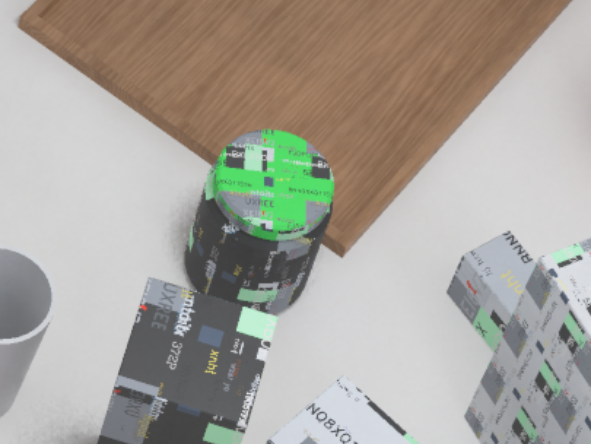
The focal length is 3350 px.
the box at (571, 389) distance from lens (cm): 189
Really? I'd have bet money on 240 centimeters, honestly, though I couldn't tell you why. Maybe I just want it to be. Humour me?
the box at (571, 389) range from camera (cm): 189
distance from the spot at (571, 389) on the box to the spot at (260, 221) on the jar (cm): 21
